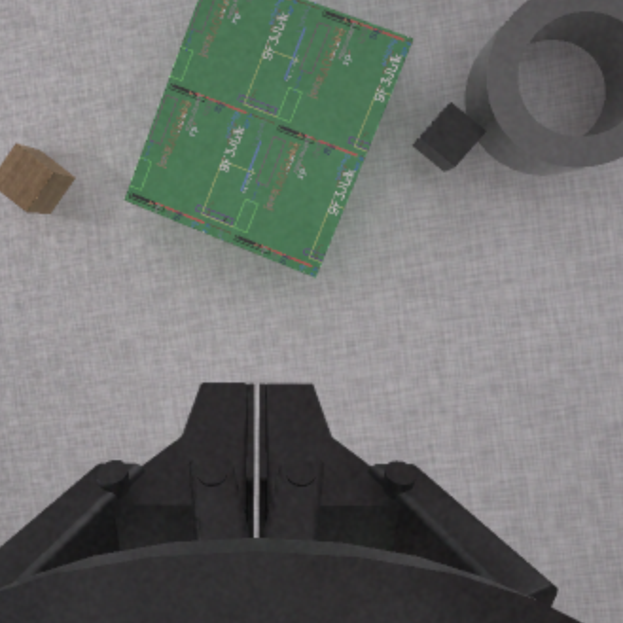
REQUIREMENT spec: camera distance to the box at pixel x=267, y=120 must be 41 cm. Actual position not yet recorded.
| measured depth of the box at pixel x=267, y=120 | 33.5 cm |
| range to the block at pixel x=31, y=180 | 35.5 cm |
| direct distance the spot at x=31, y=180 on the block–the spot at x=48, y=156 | 4.2 cm |
